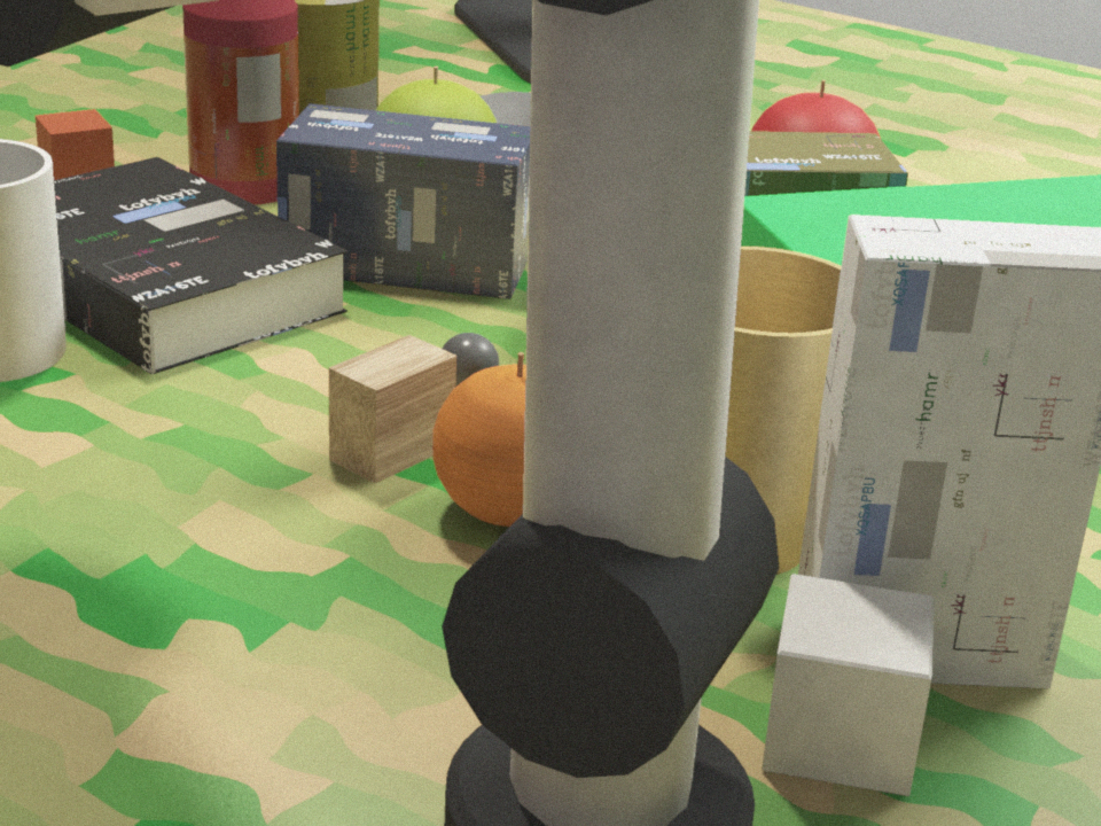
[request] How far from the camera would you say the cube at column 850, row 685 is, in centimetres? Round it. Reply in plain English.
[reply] Along the camera's viewing axis, the cube at column 850, row 685 is 60 centimetres out.
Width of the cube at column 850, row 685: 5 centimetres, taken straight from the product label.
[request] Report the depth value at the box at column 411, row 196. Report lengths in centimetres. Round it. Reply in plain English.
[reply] The z-distance from the camera to the box at column 411, row 196 is 94 centimetres.
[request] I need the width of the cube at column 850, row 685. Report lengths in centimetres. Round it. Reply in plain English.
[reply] Edge to edge, the cube at column 850, row 685 spans 5 centimetres.
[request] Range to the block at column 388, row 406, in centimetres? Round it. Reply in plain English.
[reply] Measured from the camera, the block at column 388, row 406 is 77 centimetres away.
